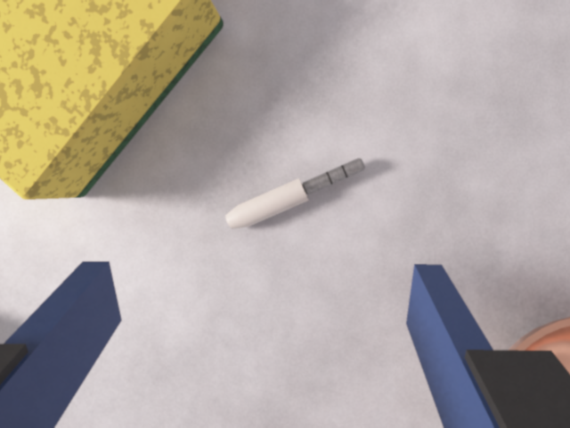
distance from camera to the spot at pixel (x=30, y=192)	167 mm
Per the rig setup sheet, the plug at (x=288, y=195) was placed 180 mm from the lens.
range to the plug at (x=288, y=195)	180 mm
